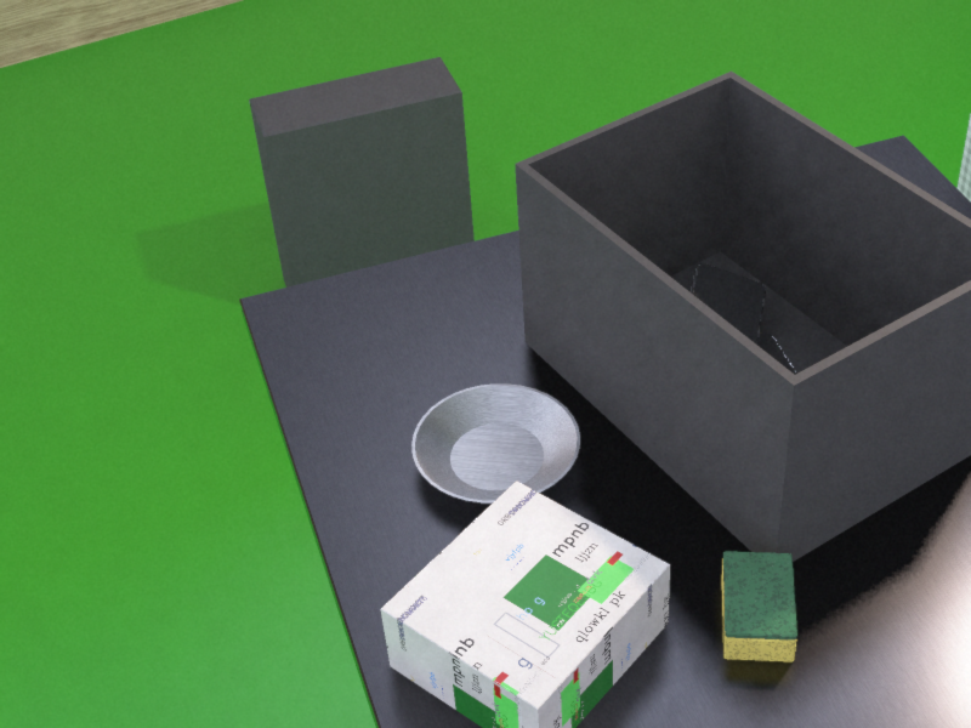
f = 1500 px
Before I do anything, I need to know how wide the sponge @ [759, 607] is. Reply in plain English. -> I'd say 5.8 centimetres.
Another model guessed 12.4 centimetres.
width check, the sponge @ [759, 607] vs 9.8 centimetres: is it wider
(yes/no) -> No.
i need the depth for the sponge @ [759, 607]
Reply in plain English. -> It's 121.8 centimetres away.
